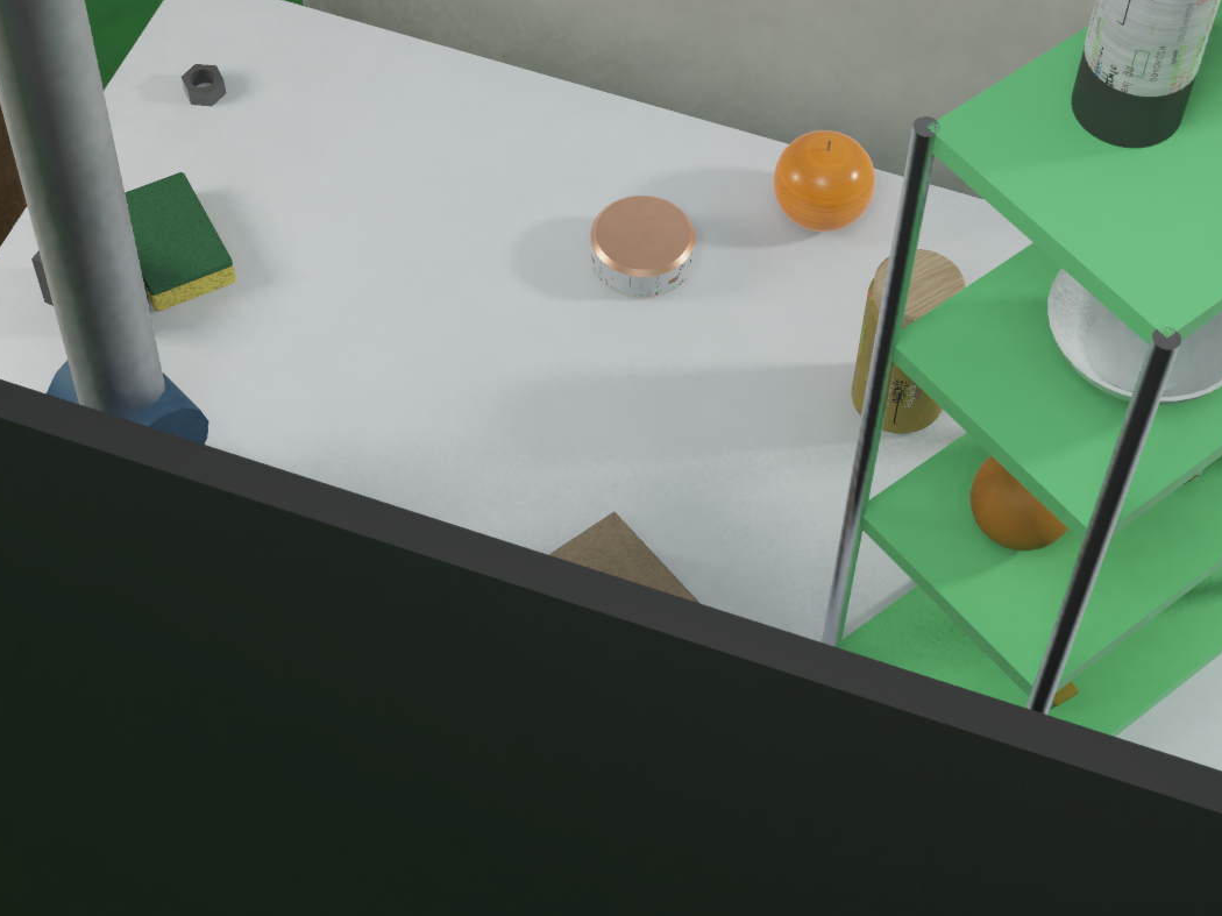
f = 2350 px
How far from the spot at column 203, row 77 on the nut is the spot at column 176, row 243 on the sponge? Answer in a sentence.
My estimate is 0.7 ft.

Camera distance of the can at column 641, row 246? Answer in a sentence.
I'd estimate 6.2 ft.

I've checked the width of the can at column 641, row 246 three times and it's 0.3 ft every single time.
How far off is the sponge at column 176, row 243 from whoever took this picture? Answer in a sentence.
The camera is 6.8 ft from the sponge at column 176, row 243.

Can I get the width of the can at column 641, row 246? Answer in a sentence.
It's 0.3 ft.

